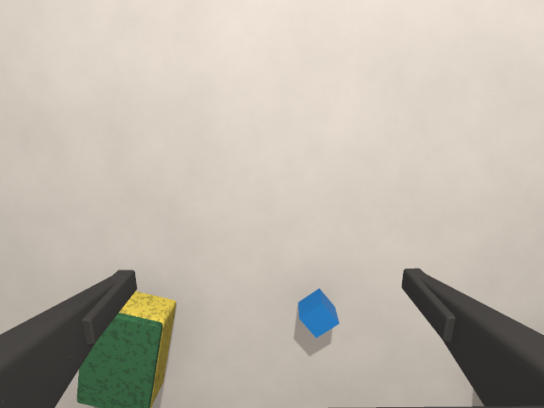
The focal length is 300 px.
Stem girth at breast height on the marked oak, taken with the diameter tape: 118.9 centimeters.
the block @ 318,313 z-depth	23.7 centimeters
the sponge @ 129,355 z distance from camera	23.8 centimeters
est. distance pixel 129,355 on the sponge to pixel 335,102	24.9 centimeters
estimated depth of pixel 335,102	21.8 centimeters
